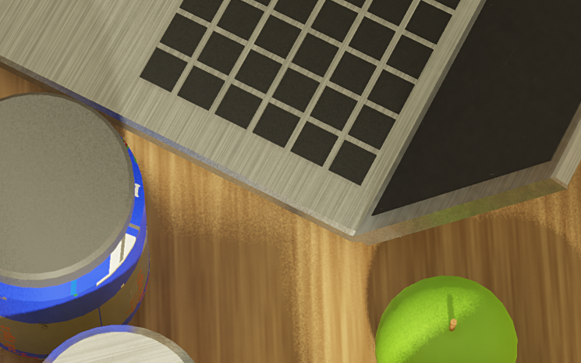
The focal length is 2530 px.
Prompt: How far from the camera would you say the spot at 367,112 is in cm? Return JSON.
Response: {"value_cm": 113.2}

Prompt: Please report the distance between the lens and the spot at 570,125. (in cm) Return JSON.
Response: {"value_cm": 95.6}

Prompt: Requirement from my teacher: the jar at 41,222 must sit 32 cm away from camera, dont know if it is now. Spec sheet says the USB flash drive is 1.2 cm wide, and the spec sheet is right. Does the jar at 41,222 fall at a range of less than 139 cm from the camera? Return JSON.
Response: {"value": true}

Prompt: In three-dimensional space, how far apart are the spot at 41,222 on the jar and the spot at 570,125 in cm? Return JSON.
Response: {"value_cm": 21.3}

